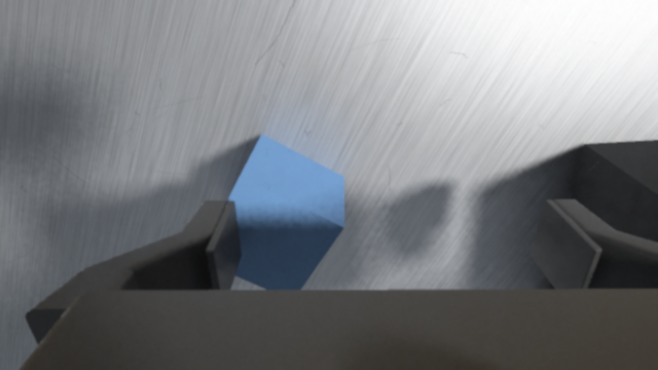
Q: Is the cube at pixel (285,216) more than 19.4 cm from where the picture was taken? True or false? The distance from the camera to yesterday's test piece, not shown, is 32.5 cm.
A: False.
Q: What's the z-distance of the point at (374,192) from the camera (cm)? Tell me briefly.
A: I'd estimate 18.4 cm.
